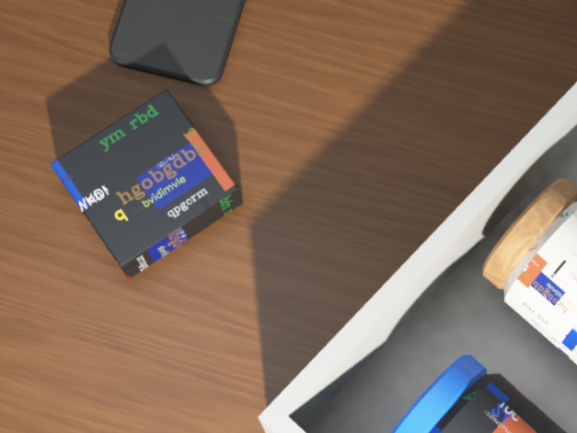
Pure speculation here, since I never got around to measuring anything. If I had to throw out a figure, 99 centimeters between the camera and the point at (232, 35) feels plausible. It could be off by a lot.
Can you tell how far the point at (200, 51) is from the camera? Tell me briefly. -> 87 centimeters or so.
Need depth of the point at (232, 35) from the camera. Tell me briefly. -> Close to 87.3 centimeters.
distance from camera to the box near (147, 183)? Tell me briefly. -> 82.6 centimeters or so.
